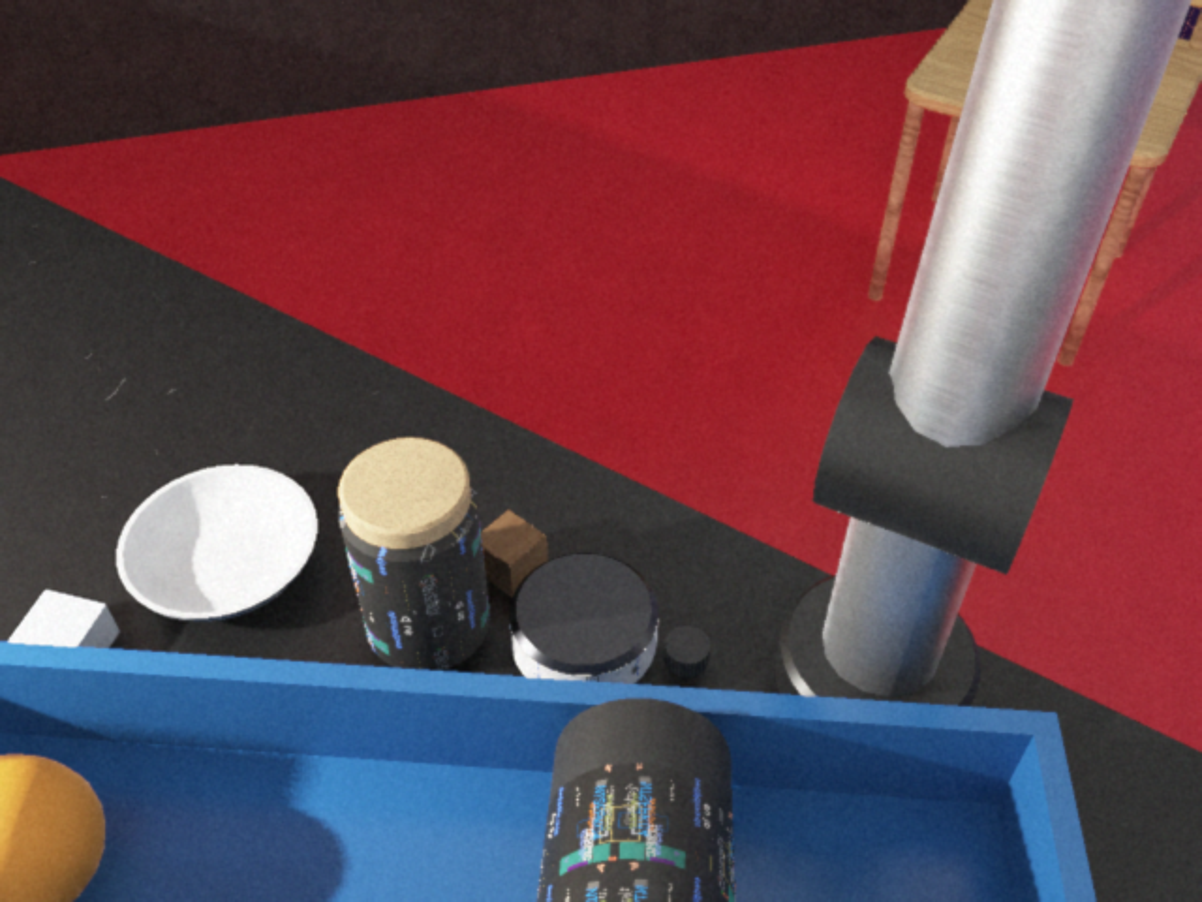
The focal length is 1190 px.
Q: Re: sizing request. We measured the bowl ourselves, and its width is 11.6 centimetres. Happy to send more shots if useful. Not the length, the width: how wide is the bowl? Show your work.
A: Real span = 11.6 cm (your figure)
So the width is 11.6 cm.
